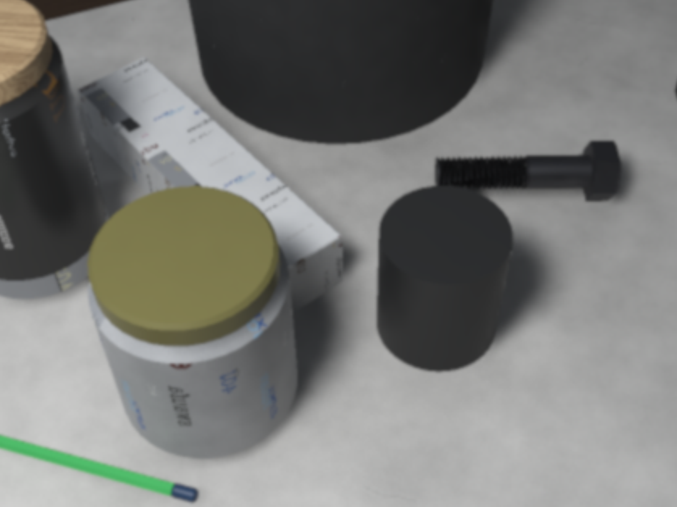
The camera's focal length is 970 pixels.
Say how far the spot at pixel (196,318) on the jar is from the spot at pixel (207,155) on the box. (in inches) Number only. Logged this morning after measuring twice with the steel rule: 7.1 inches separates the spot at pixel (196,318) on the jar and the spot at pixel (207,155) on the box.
7.1

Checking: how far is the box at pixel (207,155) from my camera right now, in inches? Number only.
21.7

